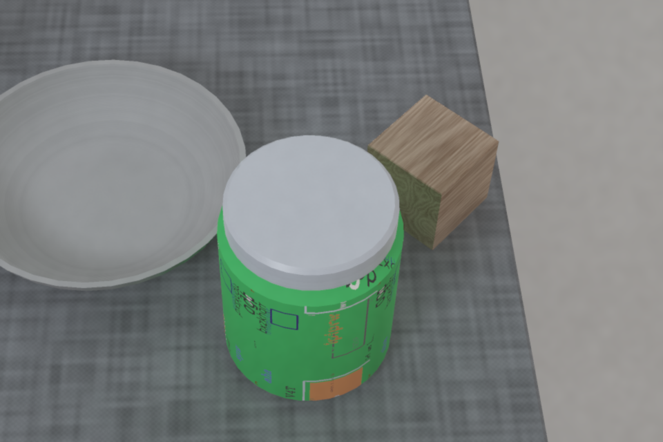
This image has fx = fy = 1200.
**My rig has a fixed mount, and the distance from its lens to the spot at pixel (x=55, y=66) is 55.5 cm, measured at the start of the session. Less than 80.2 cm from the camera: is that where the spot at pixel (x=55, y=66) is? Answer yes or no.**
Yes.

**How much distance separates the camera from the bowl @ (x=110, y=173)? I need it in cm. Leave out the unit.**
51.4

